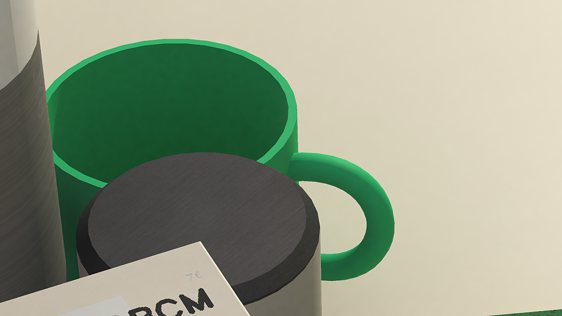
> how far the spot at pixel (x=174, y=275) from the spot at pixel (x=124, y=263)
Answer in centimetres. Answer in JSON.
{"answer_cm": 7.6}
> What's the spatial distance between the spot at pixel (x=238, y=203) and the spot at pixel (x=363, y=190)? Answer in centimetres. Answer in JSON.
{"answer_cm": 9.2}
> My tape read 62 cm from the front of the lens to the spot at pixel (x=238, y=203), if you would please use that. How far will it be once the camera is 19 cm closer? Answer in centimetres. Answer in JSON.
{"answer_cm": 43}
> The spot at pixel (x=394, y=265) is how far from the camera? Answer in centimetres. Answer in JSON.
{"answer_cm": 76.3}
